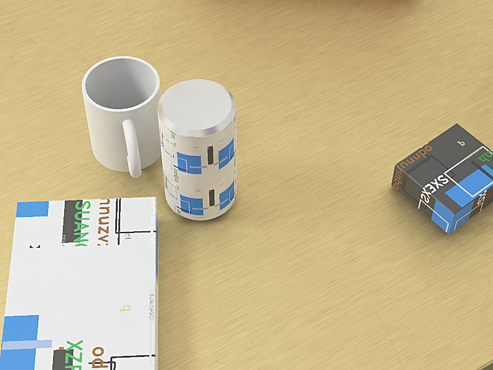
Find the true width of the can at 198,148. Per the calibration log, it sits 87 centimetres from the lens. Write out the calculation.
Distance from the camera ≈ 87.0 cm, as given
Endpoints: (161, 149), (236, 149)
Size in the image = 236 - 161 = 75 px
Focal length ≈ 1010 px
Actual size = distance from the camera × size in the image / focal length = 87.0 × 75 / 1010 = 6.5 cm
